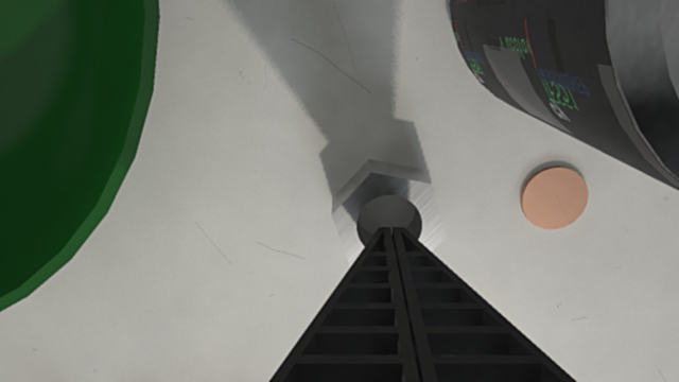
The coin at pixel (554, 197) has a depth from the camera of 183 mm.
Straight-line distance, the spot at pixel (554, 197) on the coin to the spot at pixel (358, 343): 106 mm.
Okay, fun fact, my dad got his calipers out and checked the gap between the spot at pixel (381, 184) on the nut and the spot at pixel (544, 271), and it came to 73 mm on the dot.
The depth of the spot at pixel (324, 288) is 197 mm.
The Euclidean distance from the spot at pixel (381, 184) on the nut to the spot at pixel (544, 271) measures 73 mm.
